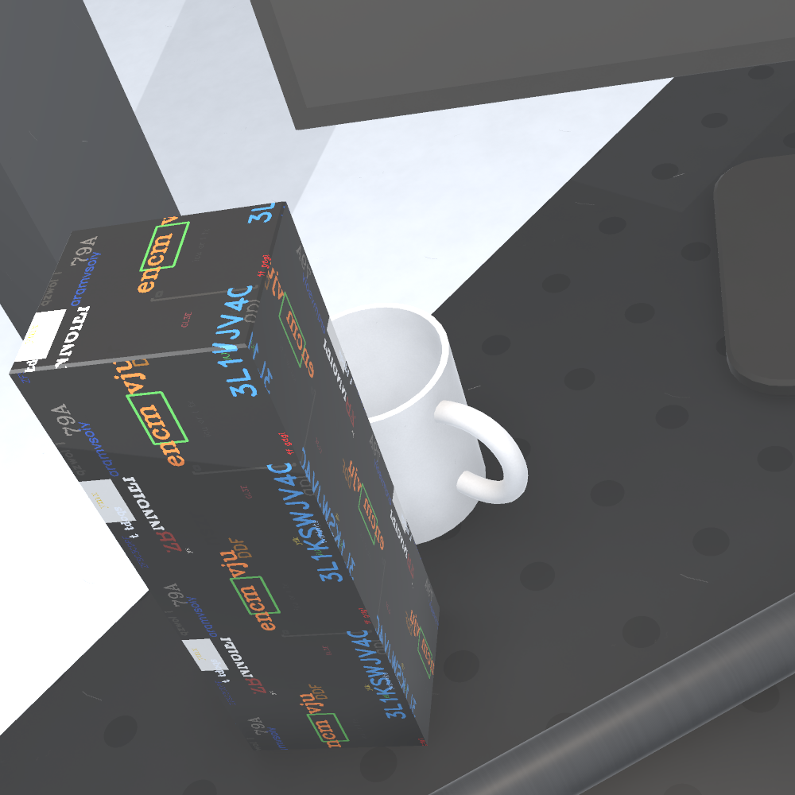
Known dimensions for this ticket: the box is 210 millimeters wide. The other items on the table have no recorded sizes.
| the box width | 210 millimeters |
